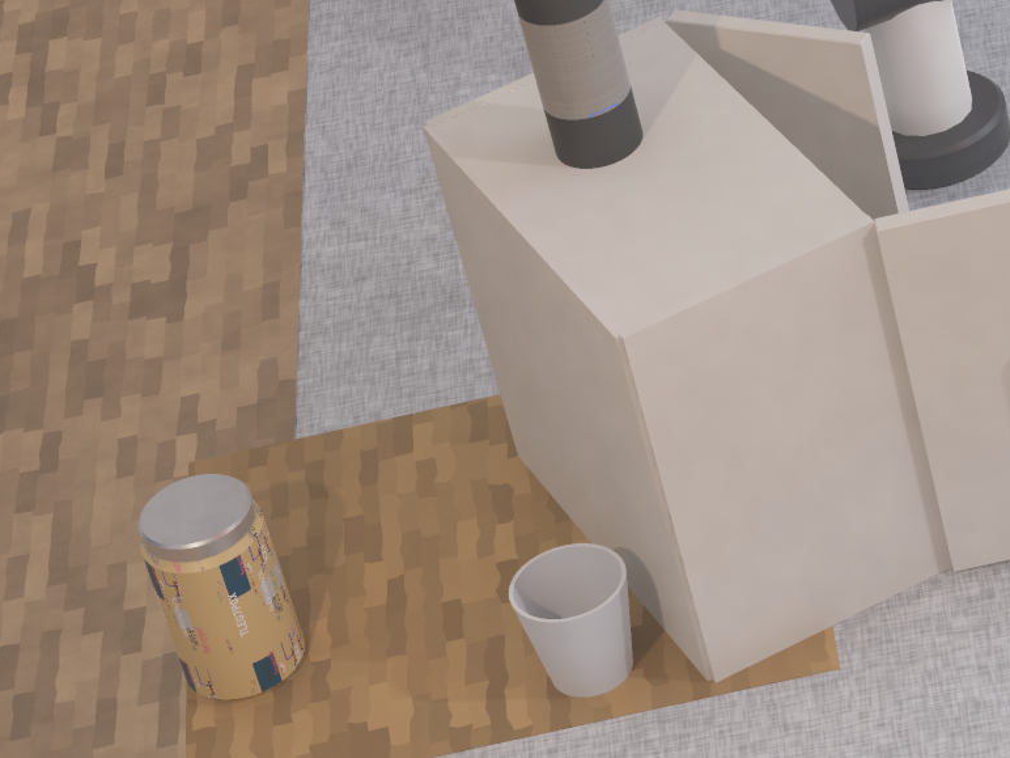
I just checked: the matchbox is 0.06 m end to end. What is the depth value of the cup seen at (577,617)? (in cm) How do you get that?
Actual span ≈ 10.1 cm
Opposite edges: (550, 550), (618, 684)
Span in pixels = √((618 − 550)² + (684 − 550)²) = 150 px
Focal length ≈ 4740 px
Distance from the camera = focal length × actual span / span in pixels = 4740 × 10.1 / 150 = 319.2 cm
